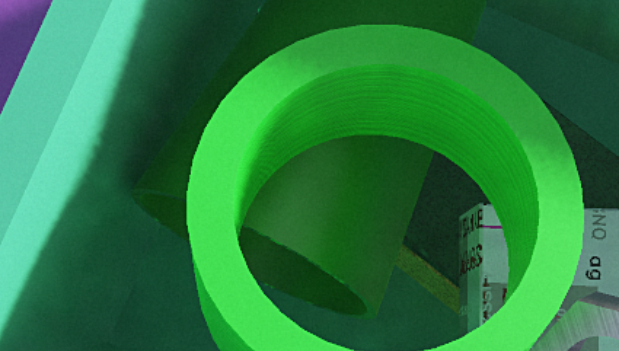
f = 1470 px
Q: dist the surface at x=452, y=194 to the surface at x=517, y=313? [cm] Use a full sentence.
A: The direct distance between the surface at x=452, y=194 and the surface at x=517, y=313 works out to 14.1 centimeters.
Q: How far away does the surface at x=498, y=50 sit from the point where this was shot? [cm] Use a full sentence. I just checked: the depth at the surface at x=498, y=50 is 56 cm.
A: Along the camera's viewing axis, the surface at x=498, y=50 is 56 centimeters out.
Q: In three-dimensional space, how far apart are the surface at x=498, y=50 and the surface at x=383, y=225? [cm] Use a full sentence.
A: Measured in 3D, the distance from the surface at x=498, y=50 to the surface at x=383, y=225 is 15.1 centimeters.
